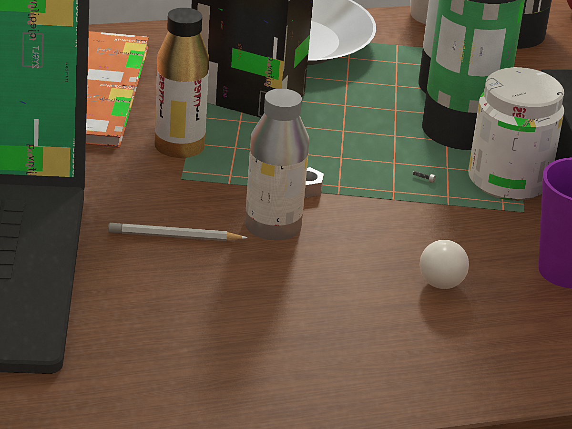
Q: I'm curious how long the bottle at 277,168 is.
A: Roughly 0.13 m.
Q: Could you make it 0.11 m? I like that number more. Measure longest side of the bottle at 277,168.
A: Roughly 0.13 m.
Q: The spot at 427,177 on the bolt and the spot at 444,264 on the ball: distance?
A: Roughly 0.17 m.
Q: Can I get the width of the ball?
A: Roughly 0.04 m.
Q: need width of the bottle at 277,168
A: Roughly 0.05 m.
